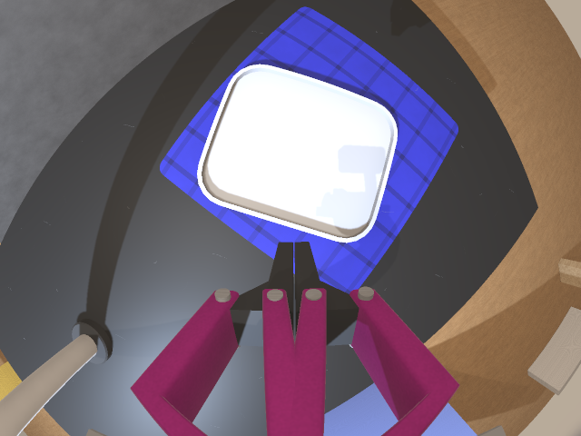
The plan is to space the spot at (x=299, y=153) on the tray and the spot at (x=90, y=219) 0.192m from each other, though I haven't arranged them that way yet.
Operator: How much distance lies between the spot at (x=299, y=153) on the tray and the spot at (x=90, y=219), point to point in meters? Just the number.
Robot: 0.355
